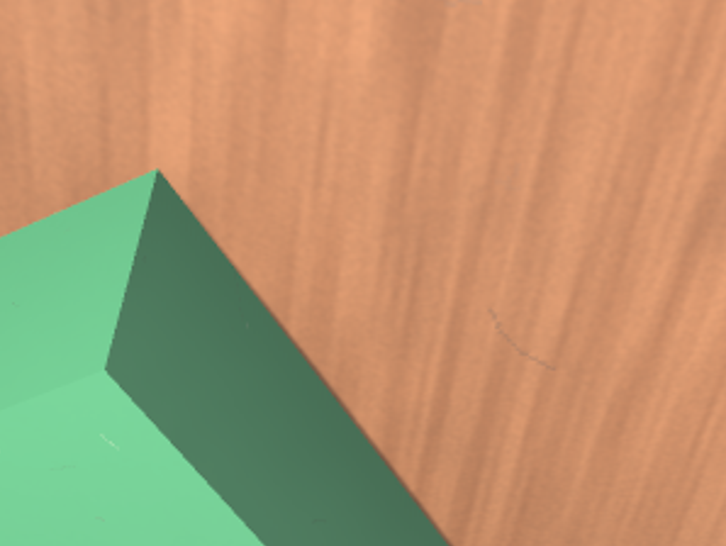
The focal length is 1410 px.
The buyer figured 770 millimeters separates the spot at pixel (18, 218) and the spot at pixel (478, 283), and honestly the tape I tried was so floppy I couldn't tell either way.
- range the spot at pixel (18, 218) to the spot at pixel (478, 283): 40 millimeters
